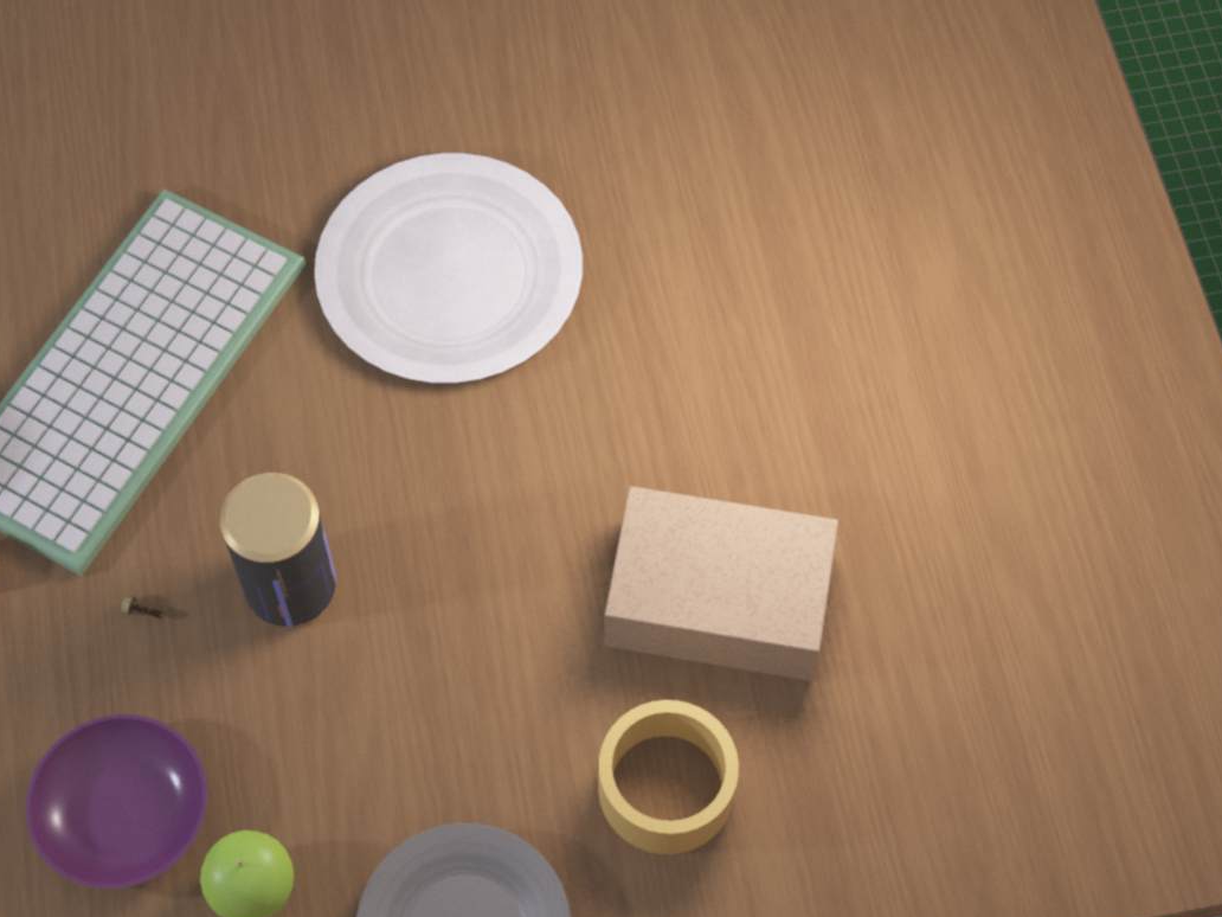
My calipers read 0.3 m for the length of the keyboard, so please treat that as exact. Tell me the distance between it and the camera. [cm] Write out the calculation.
Physical size ≈ 30.0 cm (your figure)
Endpoints: (6, 534), (231, 222)
Size in pixels = sqrt((231 - 6)^2 + (534 - 222)^2) = 385 px
Focal length ≈ 2170 px
Distance = focal length * physical size / size in pixels = 2170 * 30.0 / 385 = 169.1 cm
